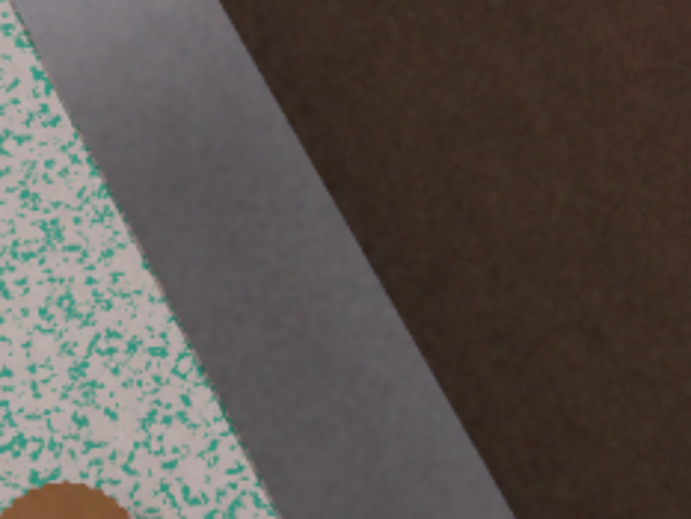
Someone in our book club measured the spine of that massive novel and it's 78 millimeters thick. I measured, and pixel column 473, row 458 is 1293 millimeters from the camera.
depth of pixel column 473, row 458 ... 1293 millimeters
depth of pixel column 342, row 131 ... 1265 millimeters
